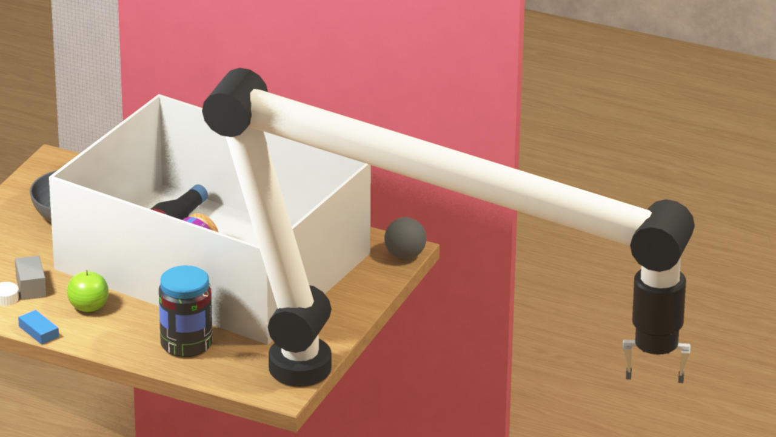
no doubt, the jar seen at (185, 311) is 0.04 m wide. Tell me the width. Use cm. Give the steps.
Real size = 4.0 cm (from the question)
So the width is 4.0 cm.
